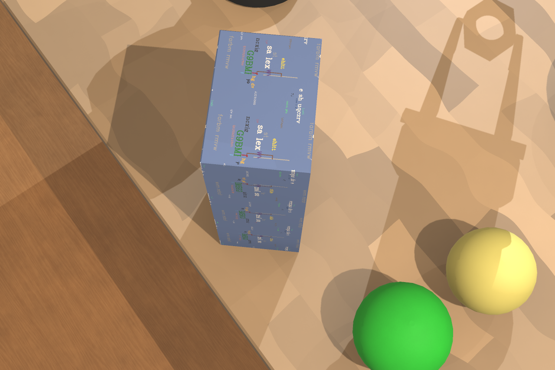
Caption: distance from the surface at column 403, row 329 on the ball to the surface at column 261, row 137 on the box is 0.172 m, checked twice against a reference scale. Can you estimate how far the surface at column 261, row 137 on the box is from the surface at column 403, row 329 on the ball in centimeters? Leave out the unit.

17.2

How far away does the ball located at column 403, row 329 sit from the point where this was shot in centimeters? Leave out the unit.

46.2

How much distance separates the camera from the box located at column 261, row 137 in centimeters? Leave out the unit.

39.7

